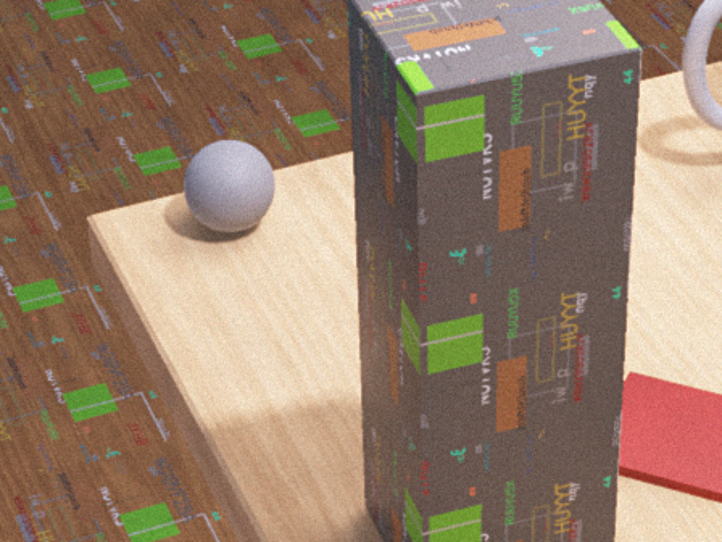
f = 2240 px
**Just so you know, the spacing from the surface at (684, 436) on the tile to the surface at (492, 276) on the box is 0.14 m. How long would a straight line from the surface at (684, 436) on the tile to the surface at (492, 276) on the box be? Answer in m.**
0.14 m

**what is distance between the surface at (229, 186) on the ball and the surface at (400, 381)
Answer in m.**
0.18 m

